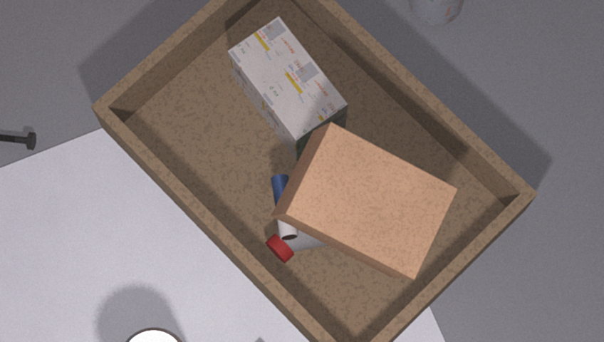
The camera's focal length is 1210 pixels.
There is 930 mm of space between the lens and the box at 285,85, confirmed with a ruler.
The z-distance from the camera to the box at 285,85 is 930 mm.
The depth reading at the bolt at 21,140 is 975 mm.
